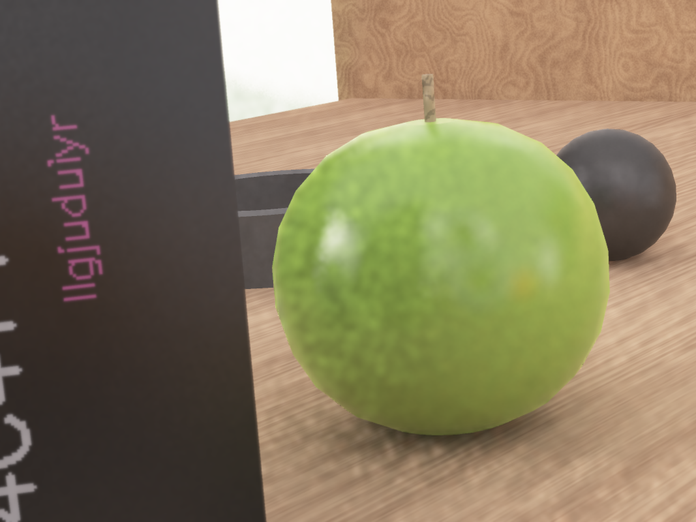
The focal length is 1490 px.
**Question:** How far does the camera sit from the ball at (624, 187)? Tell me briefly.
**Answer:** Its depth is about 462 millimetres.

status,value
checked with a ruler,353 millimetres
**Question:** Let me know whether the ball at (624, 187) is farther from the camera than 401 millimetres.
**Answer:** No

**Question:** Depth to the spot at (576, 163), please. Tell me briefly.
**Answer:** That's 358 millimetres.

